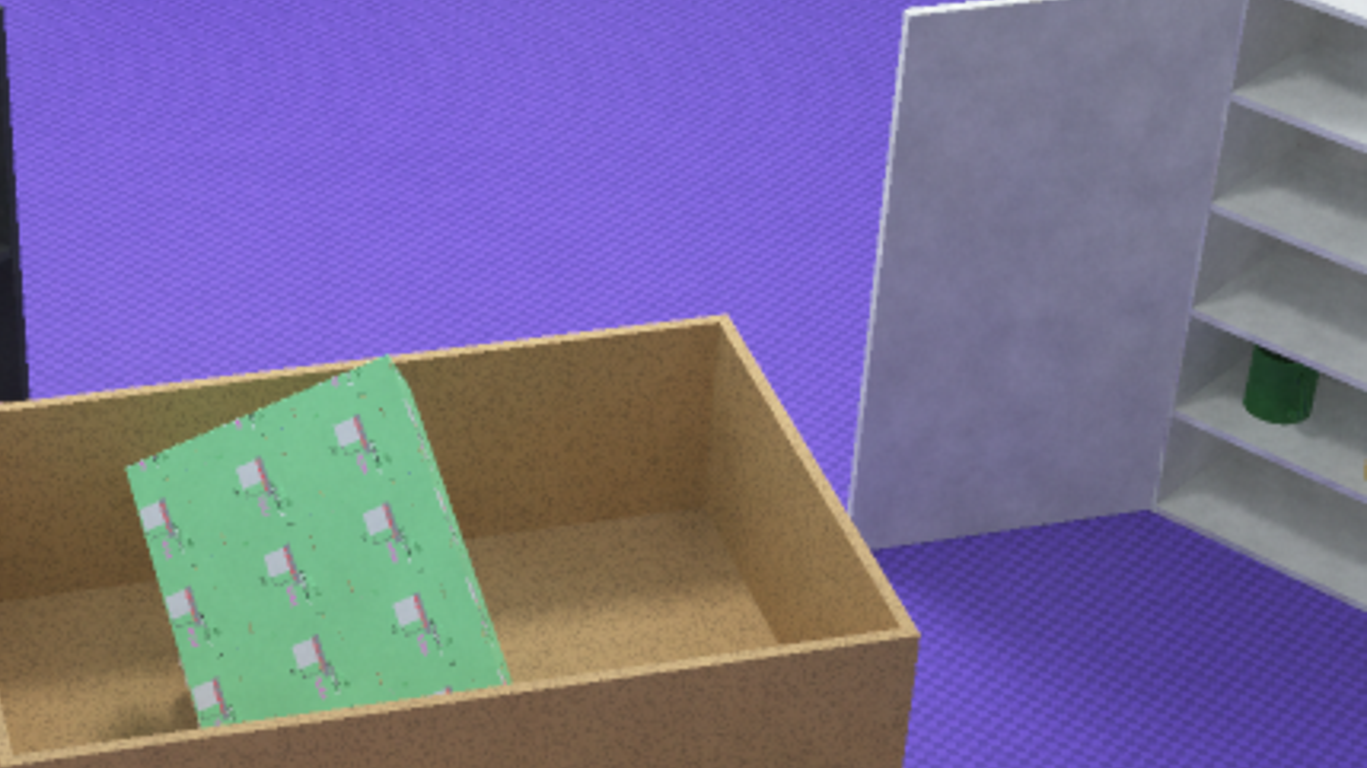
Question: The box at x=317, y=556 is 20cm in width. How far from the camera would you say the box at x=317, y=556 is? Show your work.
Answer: Physical span = 20.0 cm (your figure)
Edge pixels: (170, 616), (453, 518)
Span in pixels = √((453 - 170)² + (616 - 518)²) = 299 px
Focal length ≈ 3330 px
Distance = focal length × physical span / span in pixels = 3330 × 20.0 / 299 = 222.7 cm
